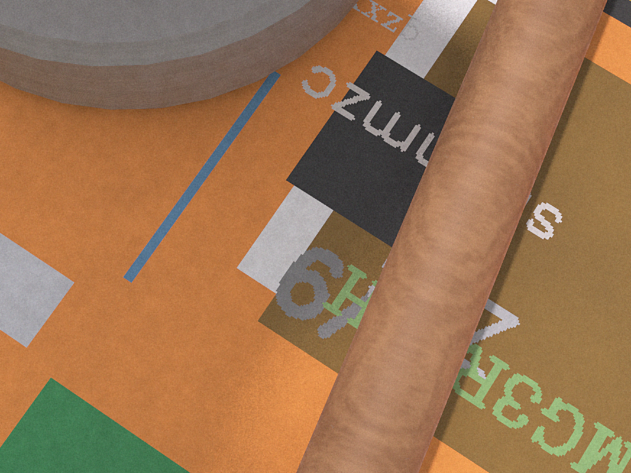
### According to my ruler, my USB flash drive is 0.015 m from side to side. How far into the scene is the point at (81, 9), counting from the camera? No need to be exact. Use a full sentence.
The point at (81, 9) sits 0.27 m from the camera.

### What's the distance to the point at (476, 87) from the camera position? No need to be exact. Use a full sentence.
The depth of the point at (476, 87) is 0.28 m.

